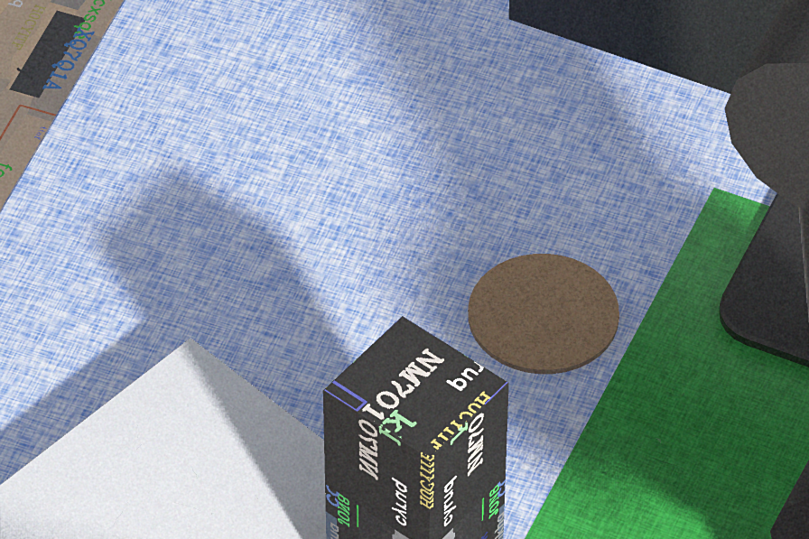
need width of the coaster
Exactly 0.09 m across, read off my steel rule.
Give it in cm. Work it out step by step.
True size ≈ 9.0 cm (your figure)
Answer: 9.0 cm
